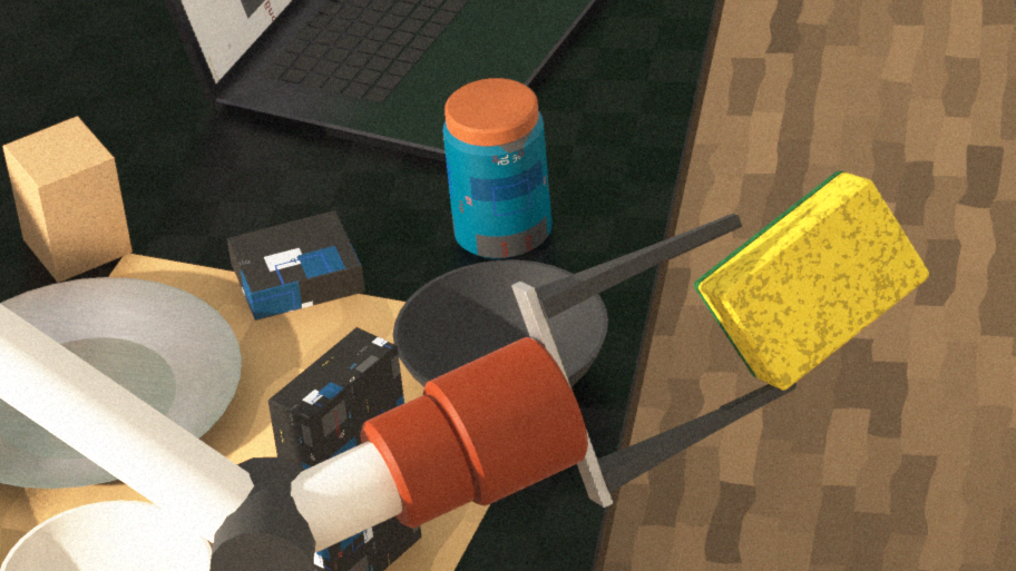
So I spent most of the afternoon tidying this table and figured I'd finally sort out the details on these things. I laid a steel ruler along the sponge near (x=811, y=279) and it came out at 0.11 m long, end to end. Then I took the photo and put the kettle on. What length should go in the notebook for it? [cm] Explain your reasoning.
Actual size ~ 11.0 cm (from the question)
Answer: 11.0 cm
